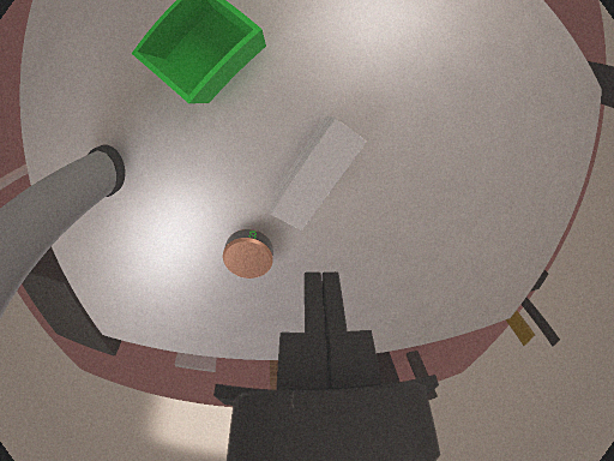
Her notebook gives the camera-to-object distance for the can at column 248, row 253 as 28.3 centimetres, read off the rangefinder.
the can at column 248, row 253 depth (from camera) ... 28.3 centimetres.
